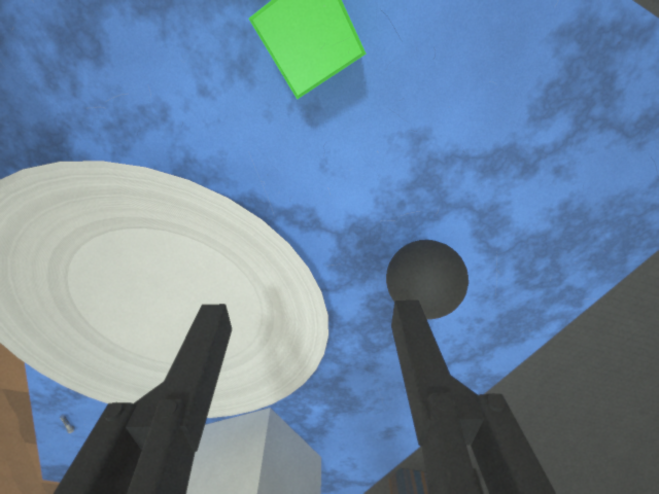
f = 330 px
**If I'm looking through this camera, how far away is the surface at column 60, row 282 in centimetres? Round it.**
~21 centimeters

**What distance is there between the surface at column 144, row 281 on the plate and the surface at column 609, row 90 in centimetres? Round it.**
~28 centimeters

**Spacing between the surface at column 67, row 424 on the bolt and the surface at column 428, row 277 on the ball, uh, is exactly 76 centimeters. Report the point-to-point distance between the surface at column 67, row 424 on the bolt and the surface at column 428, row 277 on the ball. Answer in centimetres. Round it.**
76 centimeters

